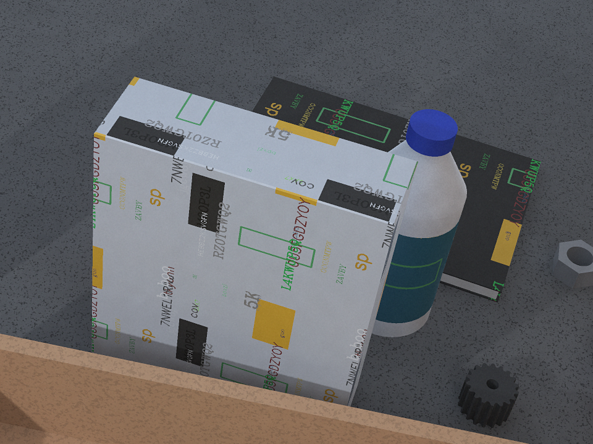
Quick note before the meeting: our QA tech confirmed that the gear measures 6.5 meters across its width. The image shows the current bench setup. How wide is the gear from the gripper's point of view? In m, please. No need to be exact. That 6.5 meters doesn't fit this picture. I'd estimate 0.03 meters.
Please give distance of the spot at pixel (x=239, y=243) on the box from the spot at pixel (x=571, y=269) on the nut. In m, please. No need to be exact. Just about 0.32 meters.
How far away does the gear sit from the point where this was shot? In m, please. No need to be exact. About 0.75 meters from the camera.
